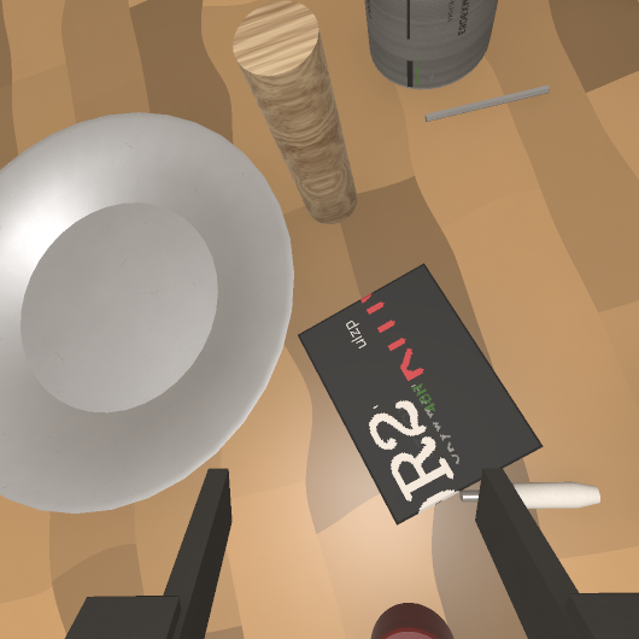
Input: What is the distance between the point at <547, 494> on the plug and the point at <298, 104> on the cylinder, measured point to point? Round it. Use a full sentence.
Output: The Euclidean distance from the point at <547, 494> on the plug to the point at <298, 104> on the cylinder measures 0.15 m.
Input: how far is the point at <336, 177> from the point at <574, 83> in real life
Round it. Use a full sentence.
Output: The straight-line distance between the point at <574, 83> and the point at <336, 177> is 0.11 m.
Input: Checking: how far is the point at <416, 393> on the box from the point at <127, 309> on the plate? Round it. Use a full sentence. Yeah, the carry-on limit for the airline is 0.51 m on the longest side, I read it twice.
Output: The Euclidean distance from the point at <416, 393> on the box to the point at <127, 309> on the plate measures 0.13 m.
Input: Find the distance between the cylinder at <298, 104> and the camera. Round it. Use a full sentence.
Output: Along the camera's viewing axis, the cylinder at <298, 104> is 0.12 m out.
